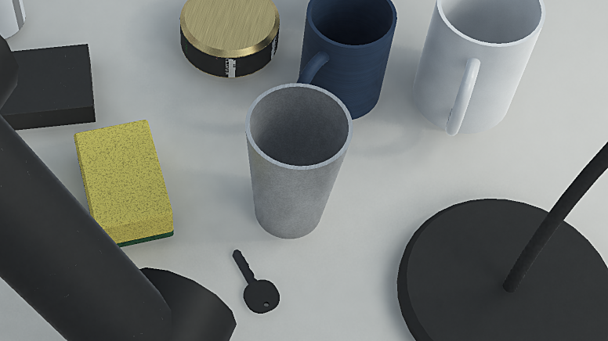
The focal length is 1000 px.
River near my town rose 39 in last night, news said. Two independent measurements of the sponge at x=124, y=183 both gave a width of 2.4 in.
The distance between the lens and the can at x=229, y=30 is 33.6 in.
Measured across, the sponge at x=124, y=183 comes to 2.4 in.
